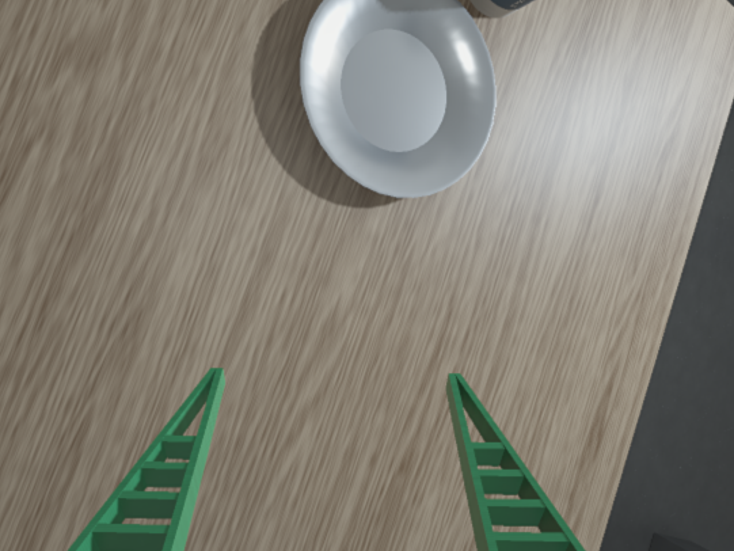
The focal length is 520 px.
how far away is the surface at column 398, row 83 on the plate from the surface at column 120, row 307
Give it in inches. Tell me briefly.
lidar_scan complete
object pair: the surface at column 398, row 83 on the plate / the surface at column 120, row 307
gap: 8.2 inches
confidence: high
Based on your figure, 8.2 inches.
